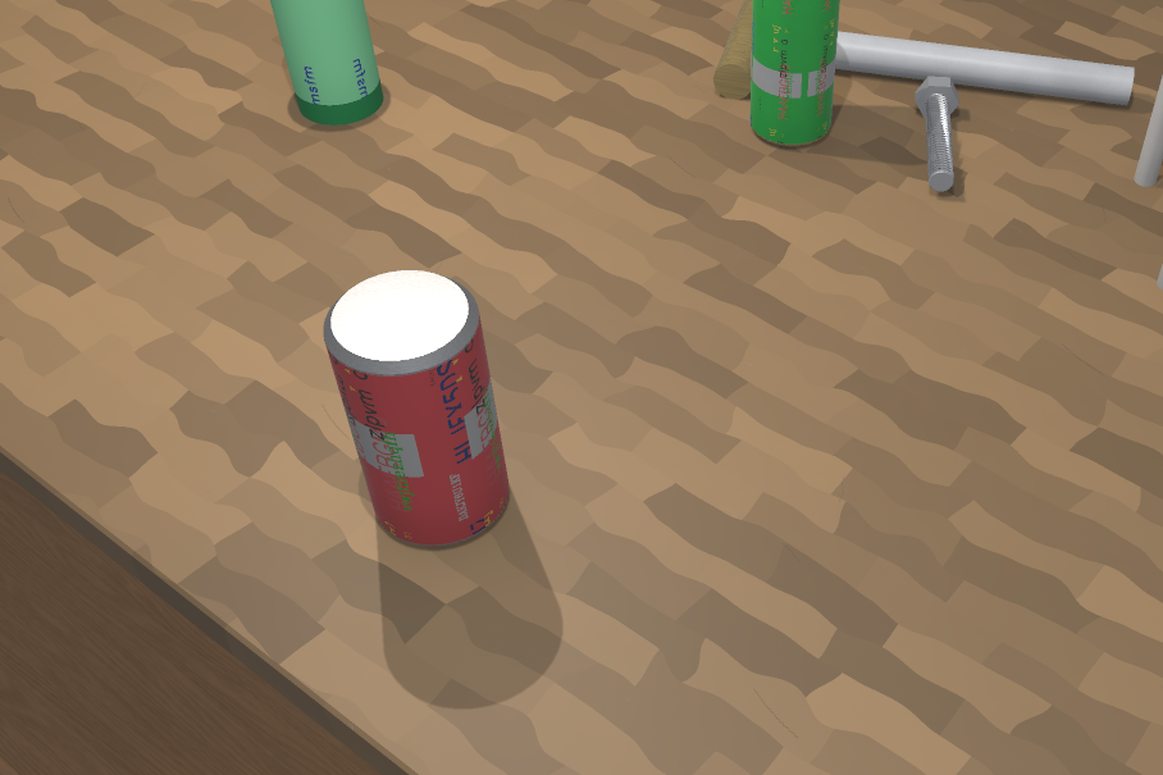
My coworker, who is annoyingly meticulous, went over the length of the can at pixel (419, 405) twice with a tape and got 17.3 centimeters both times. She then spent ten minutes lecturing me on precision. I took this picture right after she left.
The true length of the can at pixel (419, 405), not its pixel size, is 17.3 centimeters.
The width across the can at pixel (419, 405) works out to 8.5 centimeters.
